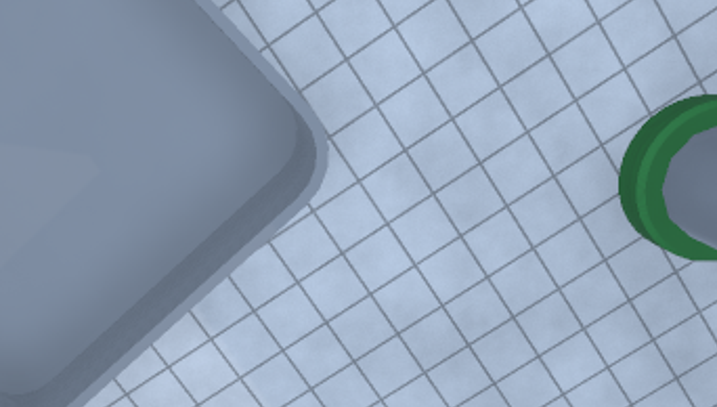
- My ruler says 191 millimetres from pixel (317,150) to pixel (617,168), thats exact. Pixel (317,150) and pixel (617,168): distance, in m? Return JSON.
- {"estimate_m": 0.191}
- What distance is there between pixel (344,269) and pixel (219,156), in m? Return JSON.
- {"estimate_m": 0.098}
